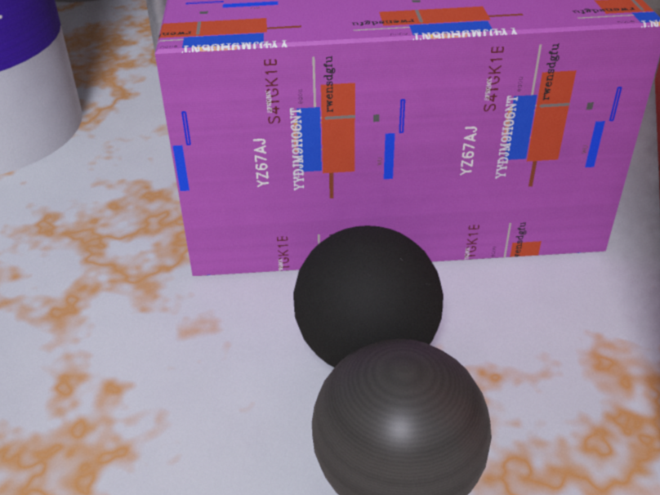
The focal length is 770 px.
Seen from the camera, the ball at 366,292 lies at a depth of 19 cm.
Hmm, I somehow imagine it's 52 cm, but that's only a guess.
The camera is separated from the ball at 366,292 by 19 cm.
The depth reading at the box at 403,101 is 21 cm.
